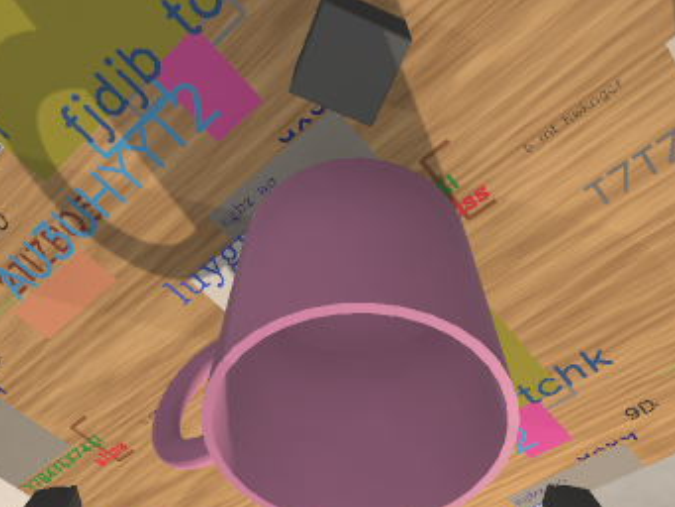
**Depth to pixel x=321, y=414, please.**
241mm.

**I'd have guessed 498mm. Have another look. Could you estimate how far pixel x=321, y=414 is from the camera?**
241mm.

